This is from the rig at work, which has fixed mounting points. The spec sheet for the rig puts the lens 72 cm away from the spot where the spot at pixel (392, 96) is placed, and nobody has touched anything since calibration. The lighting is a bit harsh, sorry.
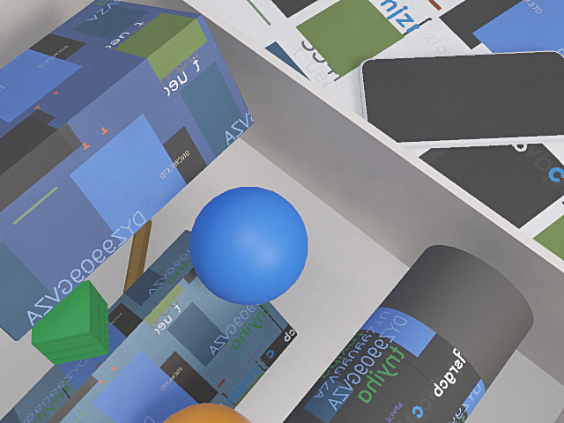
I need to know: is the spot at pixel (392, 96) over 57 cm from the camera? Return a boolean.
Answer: True
